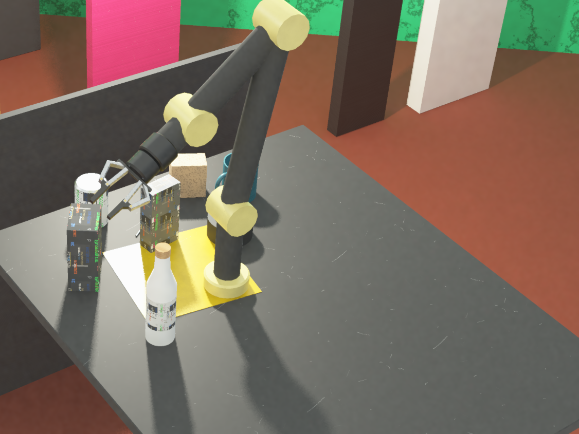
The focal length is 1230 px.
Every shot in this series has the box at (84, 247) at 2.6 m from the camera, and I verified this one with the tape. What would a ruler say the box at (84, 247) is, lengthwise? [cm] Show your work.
Depth = 260.0 cm (from the question)
Endpoints: (84, 204), (84, 290)
Size in pixels = 290 - 204 = 86 px
Physical size = depth * size in pixels / focal length = 260.0 * 86 / 1230 = 18.2 cm
